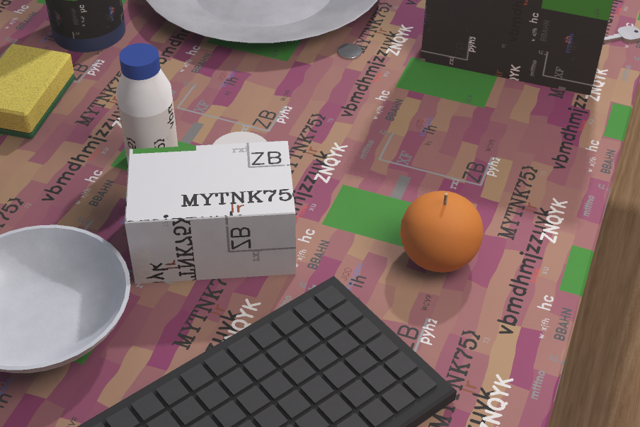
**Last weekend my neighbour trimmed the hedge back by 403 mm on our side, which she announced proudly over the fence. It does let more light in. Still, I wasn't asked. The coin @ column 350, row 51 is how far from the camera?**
approximately 982 mm

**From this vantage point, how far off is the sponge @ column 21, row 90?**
approximately 892 mm

